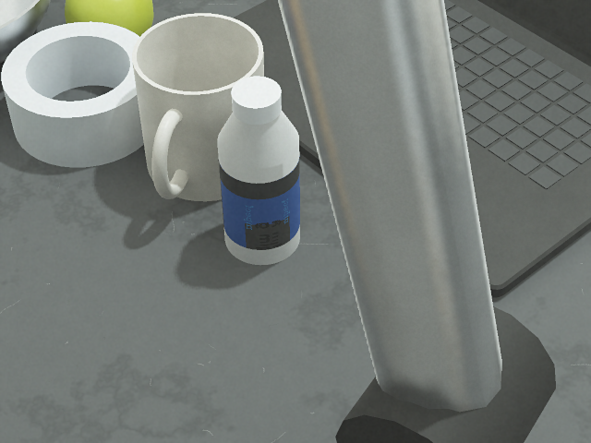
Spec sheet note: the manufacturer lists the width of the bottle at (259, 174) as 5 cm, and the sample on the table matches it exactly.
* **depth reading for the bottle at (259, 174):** 70.6 cm
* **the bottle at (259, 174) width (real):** 5 cm
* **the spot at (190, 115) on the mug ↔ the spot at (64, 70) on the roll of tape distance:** 17.6 cm
